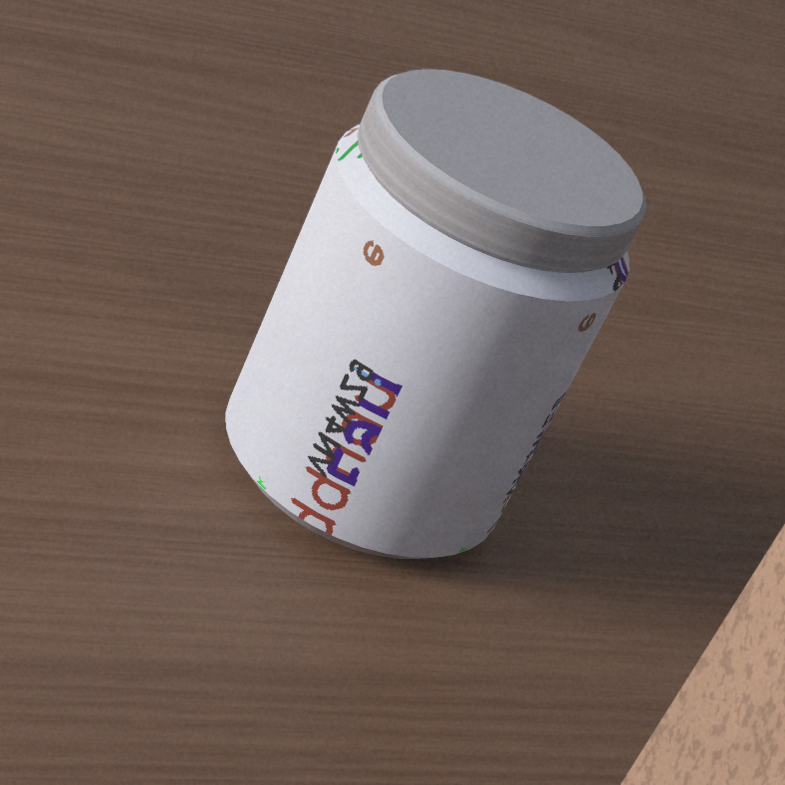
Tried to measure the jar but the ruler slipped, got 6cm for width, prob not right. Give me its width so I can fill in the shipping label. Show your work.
Depth ≈ 55.8 cm
Endpoints: (292, 249), (568, 386)
Span in pixels = √((568 - 292)² + (386 - 249)²) = 308 px
Focal length ≈ 2030 px
Physical span = depth × span in pixels / focal length = 55.8 × 308 / 2030 = 8.5 cm
